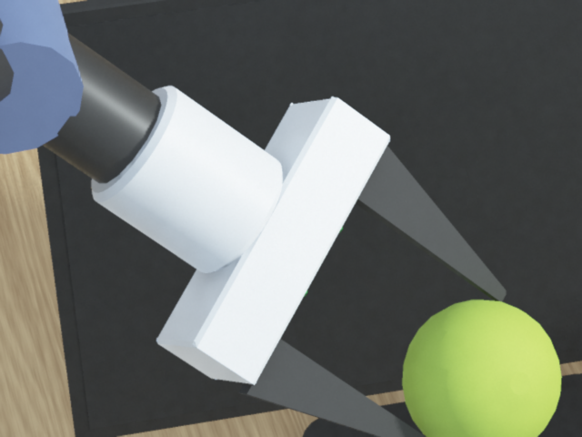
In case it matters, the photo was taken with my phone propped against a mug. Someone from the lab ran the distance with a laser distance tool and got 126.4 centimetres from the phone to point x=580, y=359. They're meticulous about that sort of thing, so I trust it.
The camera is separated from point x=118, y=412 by 121.2 centimetres.
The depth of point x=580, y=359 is 126.4 centimetres.
